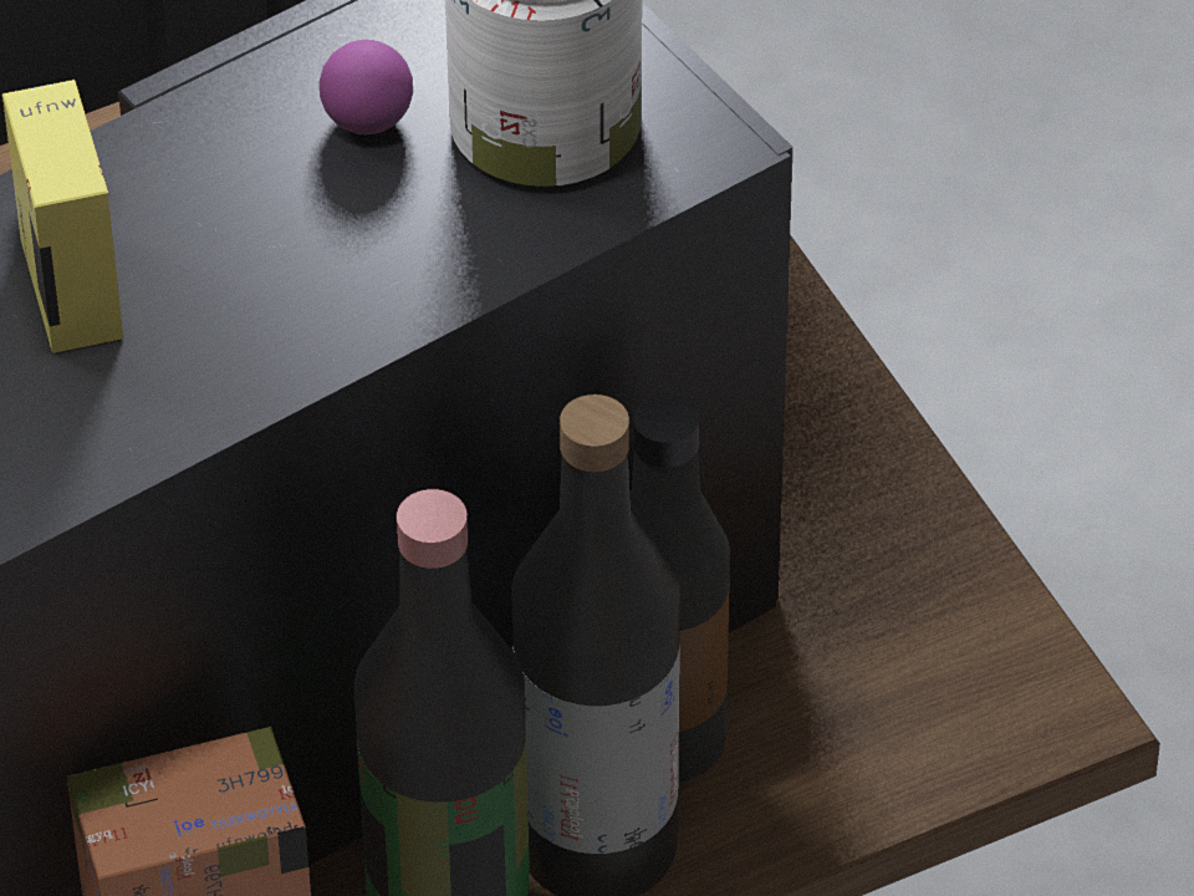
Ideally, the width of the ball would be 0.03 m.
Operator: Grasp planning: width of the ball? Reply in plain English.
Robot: Around 0.04 m, I'd say.
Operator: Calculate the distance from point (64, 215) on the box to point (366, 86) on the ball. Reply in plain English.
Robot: Roughly 0.18 m in a straight line.
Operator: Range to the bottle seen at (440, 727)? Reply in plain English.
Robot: 2.28 m.
